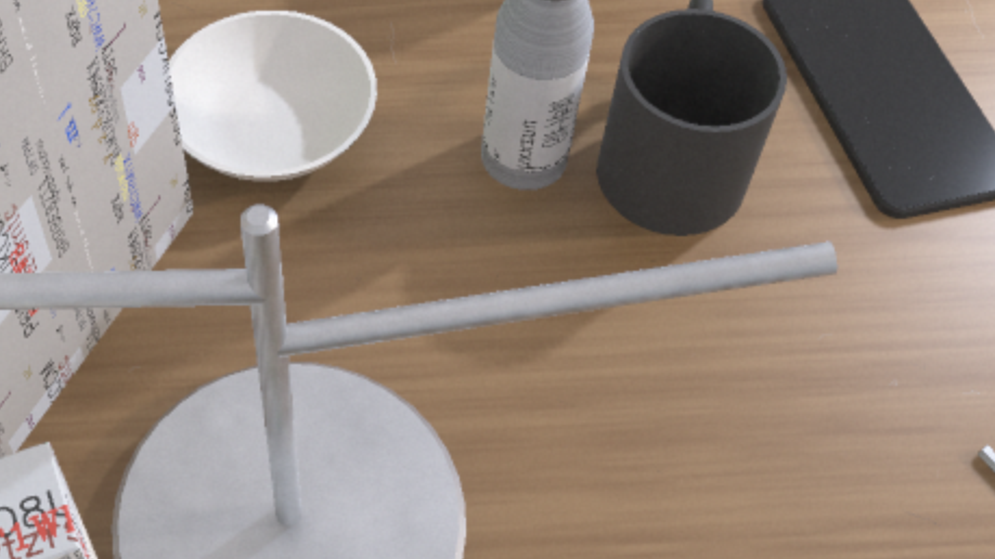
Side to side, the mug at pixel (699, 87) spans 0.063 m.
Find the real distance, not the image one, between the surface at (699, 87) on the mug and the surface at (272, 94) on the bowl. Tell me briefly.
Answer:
Straight line: 0.189 m.
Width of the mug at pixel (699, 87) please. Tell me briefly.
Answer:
0.063 m wide.
